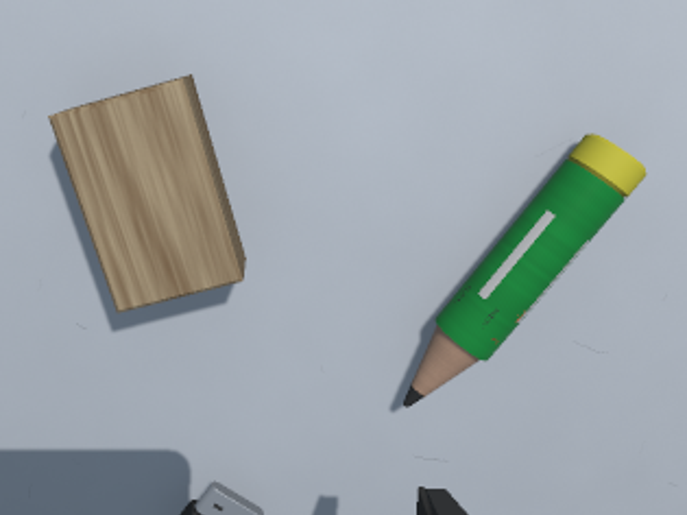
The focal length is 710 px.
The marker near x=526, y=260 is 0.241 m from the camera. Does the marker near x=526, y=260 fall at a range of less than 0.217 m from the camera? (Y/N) N.
